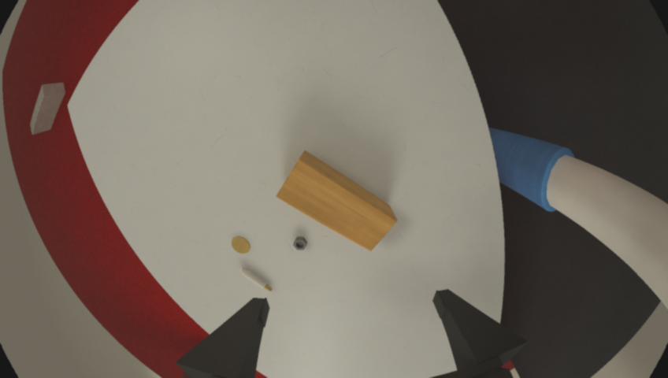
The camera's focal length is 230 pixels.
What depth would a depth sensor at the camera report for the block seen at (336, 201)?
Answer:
Depth: 18.6 centimetres.
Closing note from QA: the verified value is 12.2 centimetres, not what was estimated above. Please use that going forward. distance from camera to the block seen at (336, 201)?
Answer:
12.2 centimetres from the camera.
